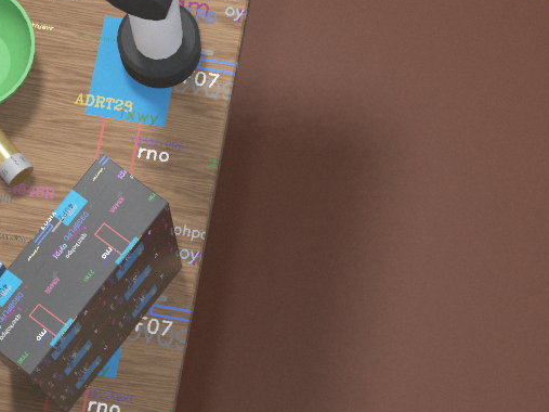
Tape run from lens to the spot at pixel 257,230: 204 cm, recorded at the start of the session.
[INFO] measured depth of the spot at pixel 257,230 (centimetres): 204
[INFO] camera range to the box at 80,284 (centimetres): 109
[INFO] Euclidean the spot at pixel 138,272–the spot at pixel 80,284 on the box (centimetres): 9
